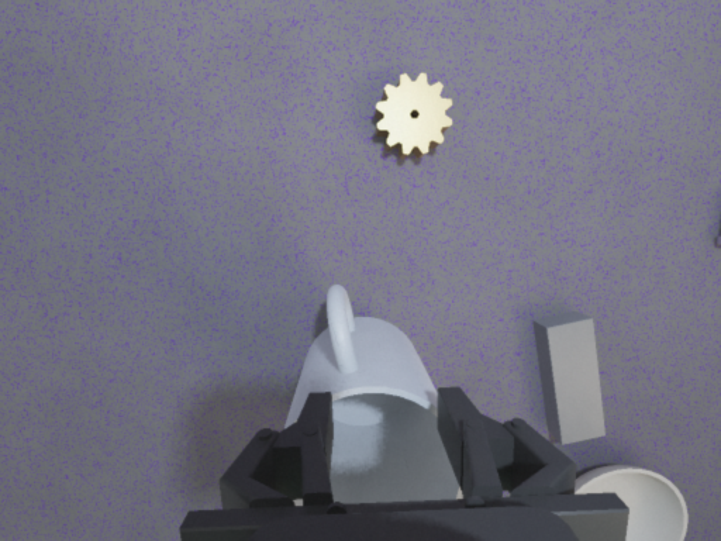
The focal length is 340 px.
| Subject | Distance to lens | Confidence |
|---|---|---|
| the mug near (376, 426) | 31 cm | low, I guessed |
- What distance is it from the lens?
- About 26.1 cm from the camera.
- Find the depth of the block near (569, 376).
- It's about 24.8 cm away.
